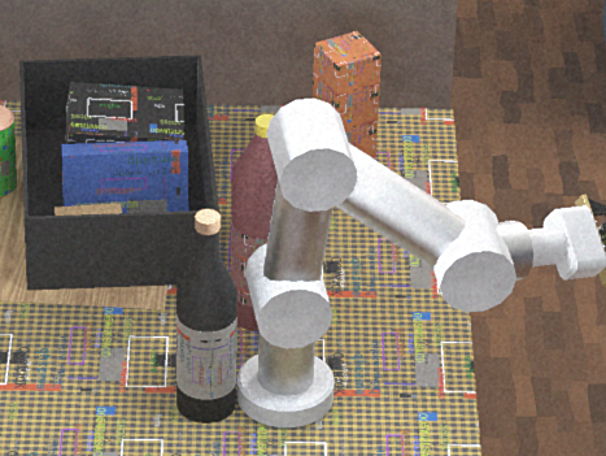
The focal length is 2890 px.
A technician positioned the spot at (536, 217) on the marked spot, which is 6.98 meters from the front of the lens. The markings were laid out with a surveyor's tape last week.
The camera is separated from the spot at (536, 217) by 6.98 meters.
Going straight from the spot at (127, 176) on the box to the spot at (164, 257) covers 0.22 meters.
